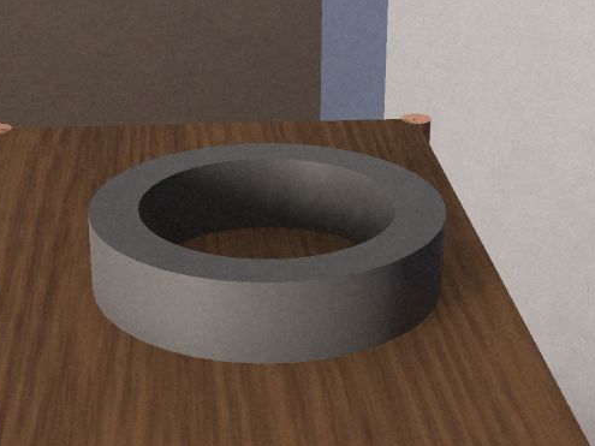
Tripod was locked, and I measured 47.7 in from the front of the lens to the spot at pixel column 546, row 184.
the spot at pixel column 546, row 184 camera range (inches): 47.7
